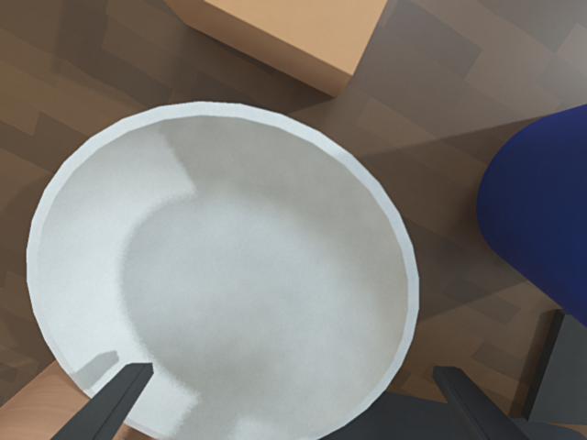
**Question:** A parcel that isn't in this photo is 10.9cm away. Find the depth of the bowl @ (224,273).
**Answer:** About 11.3cm.

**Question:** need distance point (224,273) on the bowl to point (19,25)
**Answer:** About 11.4cm.

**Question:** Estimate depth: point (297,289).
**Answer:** About 11.4cm.

